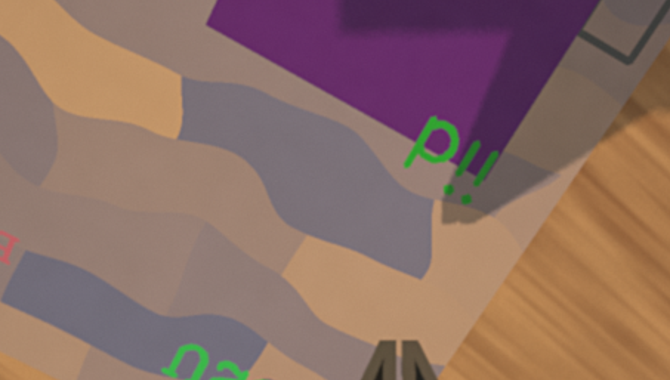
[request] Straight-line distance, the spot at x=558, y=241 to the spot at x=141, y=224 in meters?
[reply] 0.109m
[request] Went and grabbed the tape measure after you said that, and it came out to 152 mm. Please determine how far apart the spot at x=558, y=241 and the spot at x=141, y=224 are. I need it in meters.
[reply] 0.152m
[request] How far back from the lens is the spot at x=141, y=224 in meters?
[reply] 0.223m
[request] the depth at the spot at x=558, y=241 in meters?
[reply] 0.209m
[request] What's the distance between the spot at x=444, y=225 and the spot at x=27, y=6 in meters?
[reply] 0.16m
